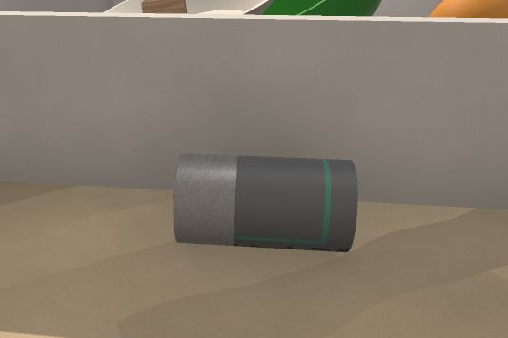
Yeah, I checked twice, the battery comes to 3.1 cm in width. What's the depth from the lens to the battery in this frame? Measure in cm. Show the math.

Actual size ~ 3.1 cm, as given
Opposite edges: (263, 247), (268, 157)
Size in pixels = sqrt((268 - 263)**2 + (247 - 157)**2) = 90 px
Focal length ~ 550 px
Depth = focal length * actual size / size in pixels = 550 * 3.1 / 90 = 18.9 cm
